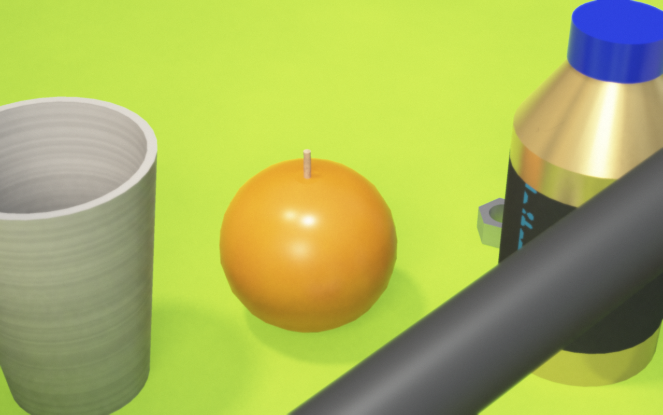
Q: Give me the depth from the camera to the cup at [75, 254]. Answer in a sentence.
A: I'd say 33.5 centimeters.
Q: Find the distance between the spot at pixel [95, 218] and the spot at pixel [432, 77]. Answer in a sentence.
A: I'd say 27.5 centimeters.
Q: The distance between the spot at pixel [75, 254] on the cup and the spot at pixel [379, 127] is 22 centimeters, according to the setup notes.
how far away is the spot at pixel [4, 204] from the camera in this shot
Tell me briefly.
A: 37.4 centimeters from the camera.
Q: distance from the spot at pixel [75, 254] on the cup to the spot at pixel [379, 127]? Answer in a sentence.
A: The answer is 22 centimeters.
